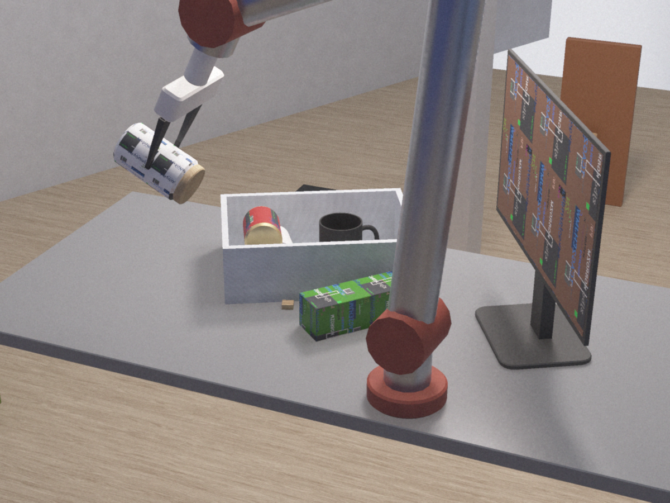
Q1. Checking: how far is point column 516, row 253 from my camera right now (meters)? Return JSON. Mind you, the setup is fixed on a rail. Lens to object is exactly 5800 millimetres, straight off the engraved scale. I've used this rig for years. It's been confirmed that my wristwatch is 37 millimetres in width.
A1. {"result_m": 5.8}

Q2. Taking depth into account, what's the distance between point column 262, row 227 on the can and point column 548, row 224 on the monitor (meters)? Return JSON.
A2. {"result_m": 0.7}

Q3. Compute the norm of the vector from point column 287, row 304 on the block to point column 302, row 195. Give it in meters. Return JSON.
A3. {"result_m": 0.38}

